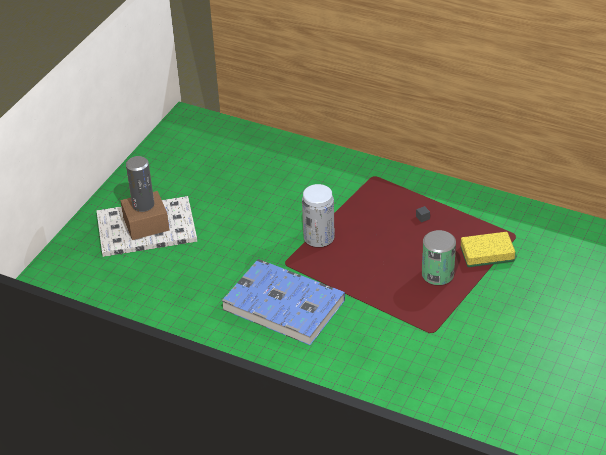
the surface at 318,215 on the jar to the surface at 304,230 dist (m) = 0.08
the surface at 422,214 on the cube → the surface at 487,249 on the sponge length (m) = 0.2
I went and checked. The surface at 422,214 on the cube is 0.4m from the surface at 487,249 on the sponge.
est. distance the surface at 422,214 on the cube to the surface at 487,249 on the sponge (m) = 0.4
